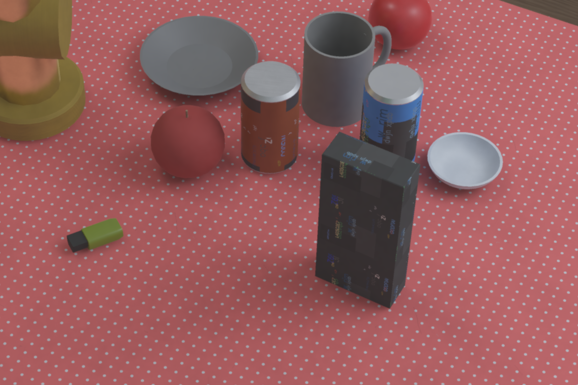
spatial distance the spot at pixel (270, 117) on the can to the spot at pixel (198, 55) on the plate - 0.8ft.
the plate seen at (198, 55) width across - 0.5ft.
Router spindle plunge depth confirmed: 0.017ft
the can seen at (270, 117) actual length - 0.4ft.
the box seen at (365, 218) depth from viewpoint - 5ft.
